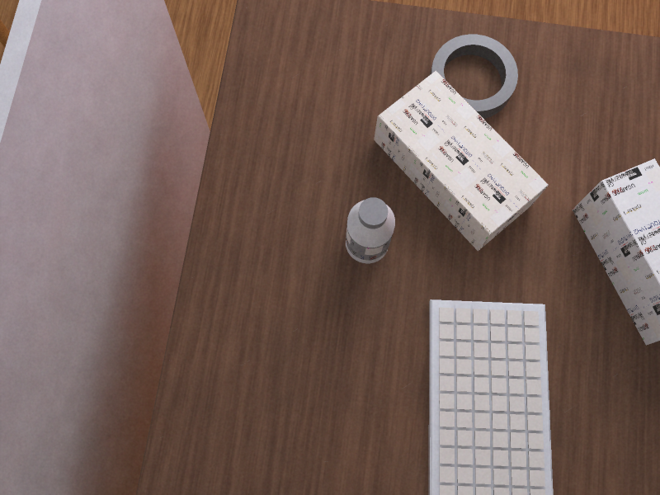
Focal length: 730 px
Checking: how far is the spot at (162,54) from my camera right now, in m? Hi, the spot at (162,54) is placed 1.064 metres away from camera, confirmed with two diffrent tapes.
1.064 metres
